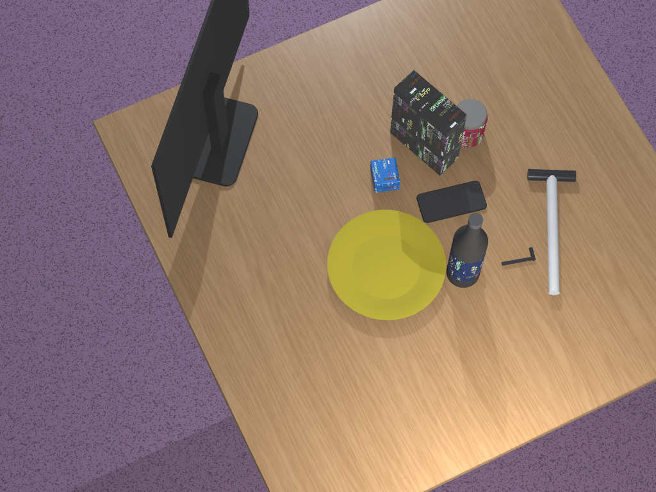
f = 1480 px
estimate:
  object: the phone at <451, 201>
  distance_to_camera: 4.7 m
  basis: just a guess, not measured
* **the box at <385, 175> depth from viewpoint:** 3.41 m
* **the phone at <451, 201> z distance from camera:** 3.42 m
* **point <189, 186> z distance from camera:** 3.35 m
